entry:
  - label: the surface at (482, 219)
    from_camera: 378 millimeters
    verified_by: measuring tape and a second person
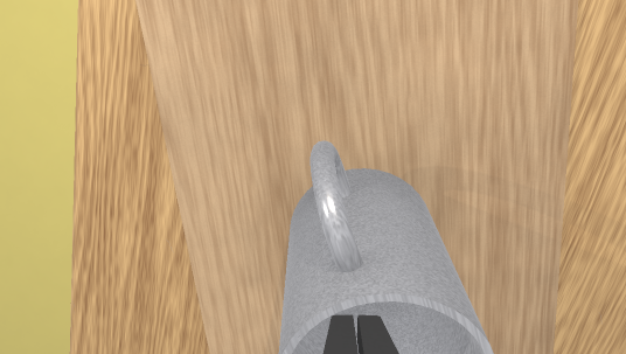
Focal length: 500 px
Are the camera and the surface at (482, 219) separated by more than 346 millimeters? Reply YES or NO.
YES.

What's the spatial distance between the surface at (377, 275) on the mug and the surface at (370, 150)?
130 millimeters.

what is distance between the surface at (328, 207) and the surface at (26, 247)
1607 millimeters.

